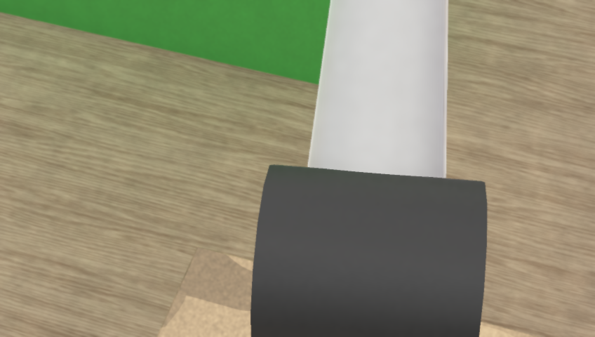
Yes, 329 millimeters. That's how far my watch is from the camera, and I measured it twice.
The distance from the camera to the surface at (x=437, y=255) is 446 millimeters.
